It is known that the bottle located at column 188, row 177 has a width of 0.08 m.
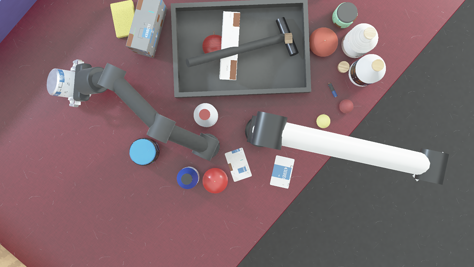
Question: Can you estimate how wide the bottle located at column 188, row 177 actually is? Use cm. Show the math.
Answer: Physical size = 8.0 cm (given)
No estimate is needed, so the answer is 8.0 cm.
